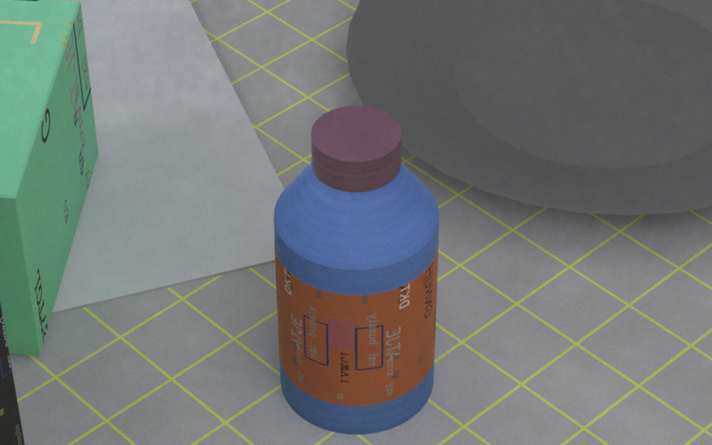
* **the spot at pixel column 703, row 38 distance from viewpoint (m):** 0.865
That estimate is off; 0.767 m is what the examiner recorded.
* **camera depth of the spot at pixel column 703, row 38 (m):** 0.767
